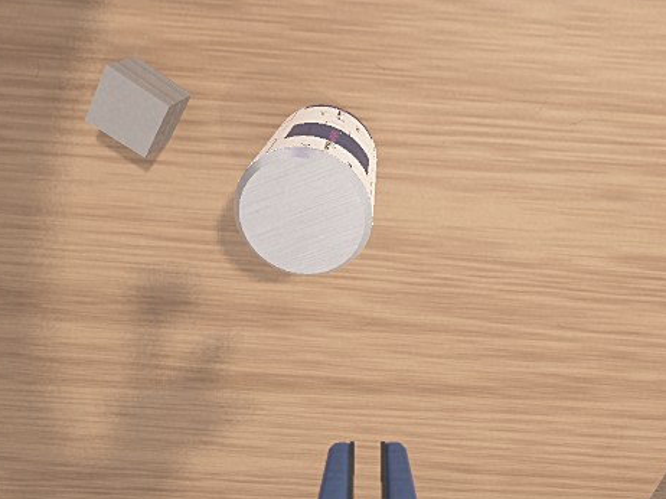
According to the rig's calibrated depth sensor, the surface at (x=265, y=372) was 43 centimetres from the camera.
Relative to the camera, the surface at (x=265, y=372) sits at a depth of 43 centimetres.
